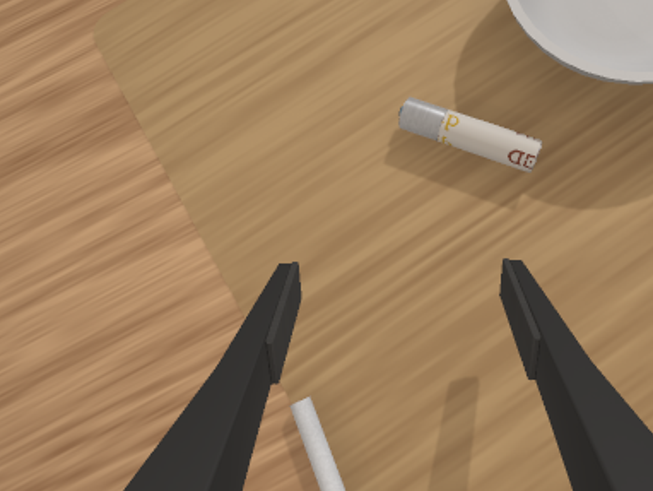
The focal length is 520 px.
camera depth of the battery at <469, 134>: 0.15m
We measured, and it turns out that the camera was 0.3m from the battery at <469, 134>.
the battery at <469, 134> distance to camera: 0.3m
